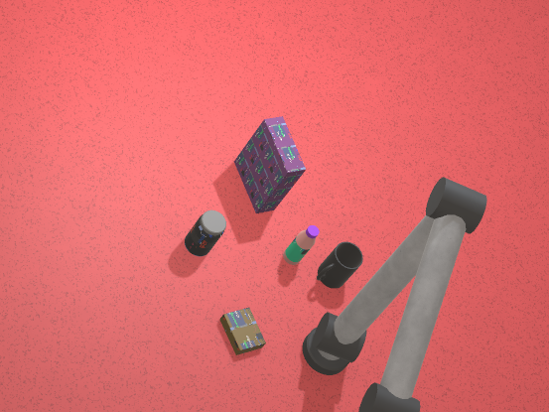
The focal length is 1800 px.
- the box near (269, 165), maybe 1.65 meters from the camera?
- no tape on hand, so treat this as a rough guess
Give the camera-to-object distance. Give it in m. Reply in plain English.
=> Approximately 4.4 meters.
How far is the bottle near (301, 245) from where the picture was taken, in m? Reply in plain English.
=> Depth: 4.38 meters.
